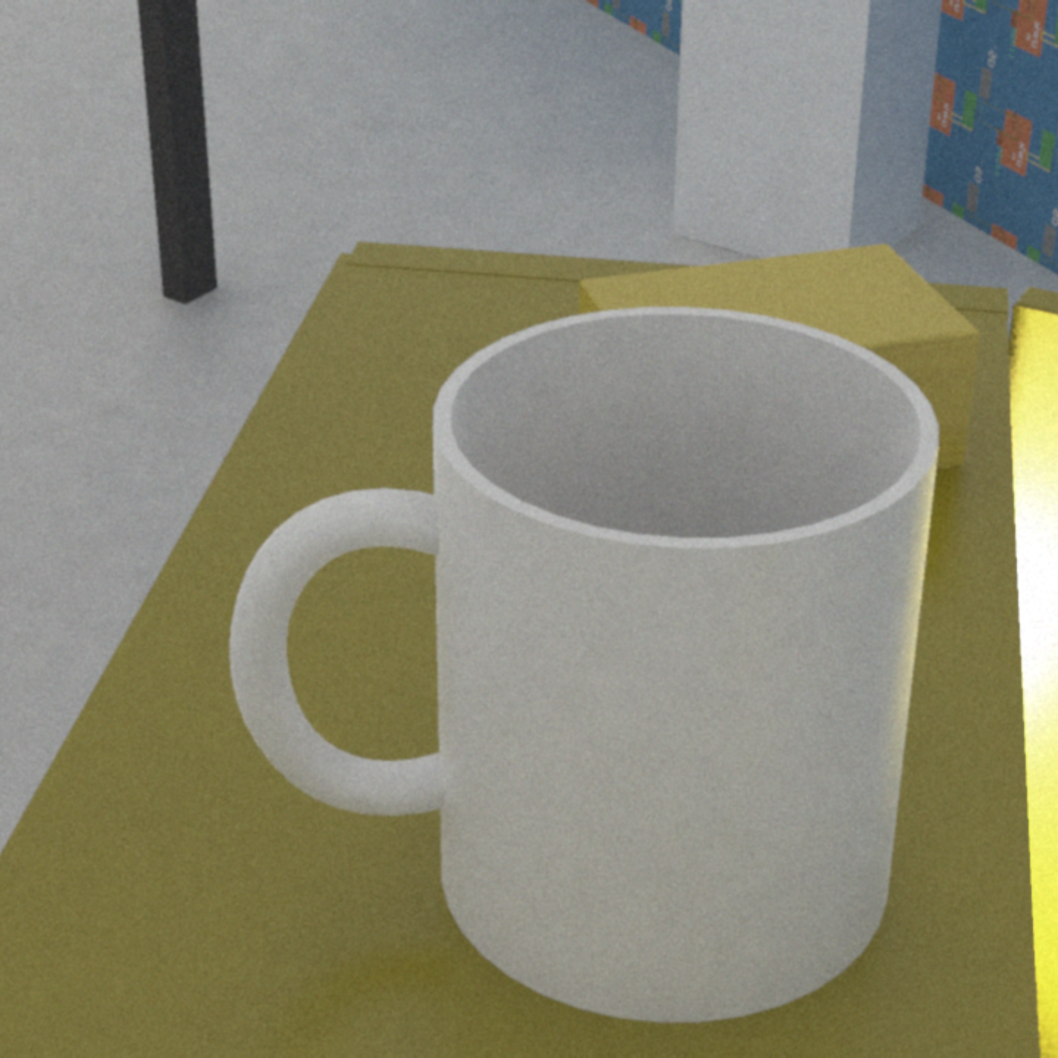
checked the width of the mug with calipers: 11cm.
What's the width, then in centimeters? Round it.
11cm, going by the figure you gave.
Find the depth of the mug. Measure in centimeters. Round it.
Depth: 34cm.
